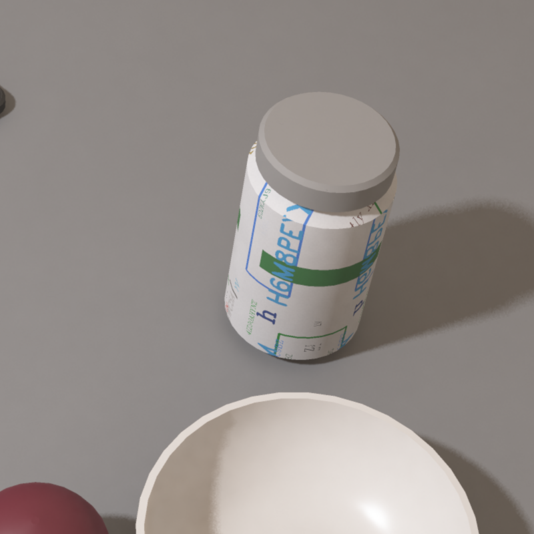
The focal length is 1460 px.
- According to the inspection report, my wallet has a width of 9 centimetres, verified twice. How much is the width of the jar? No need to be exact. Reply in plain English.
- roughly 6 centimetres
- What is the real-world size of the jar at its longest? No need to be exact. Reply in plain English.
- Roughly 12 centimetres.
